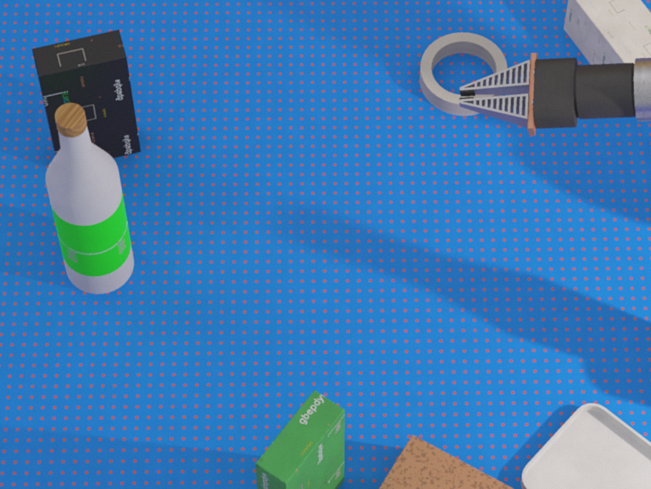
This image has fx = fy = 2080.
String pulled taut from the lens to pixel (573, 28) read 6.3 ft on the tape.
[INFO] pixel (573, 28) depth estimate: 6.3 ft
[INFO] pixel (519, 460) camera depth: 5.7 ft
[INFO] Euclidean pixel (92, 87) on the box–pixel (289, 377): 1 ft
